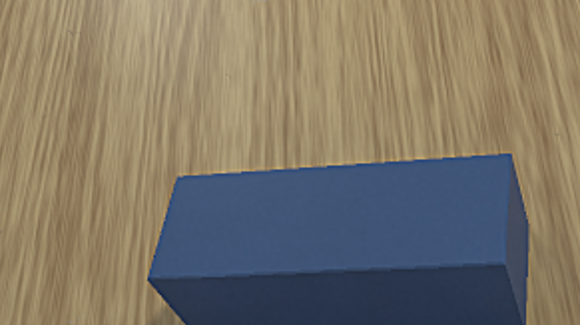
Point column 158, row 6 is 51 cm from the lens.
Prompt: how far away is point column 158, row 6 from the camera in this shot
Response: 51 cm

